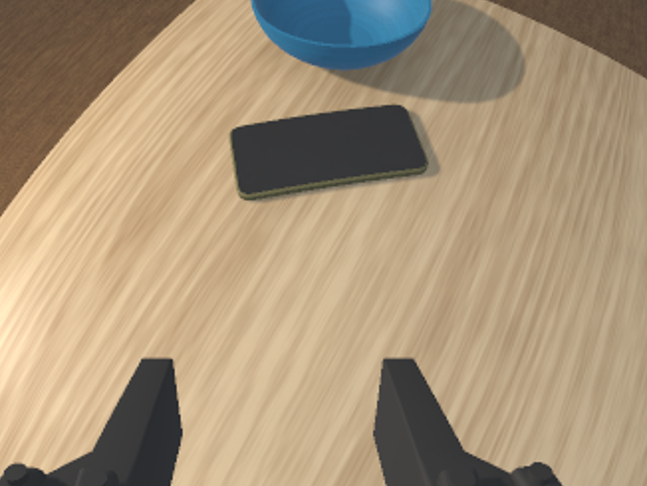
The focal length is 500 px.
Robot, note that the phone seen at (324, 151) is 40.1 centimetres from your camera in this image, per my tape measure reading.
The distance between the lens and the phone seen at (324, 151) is 40.1 centimetres.
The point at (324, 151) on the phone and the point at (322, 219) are 6 centimetres apart.
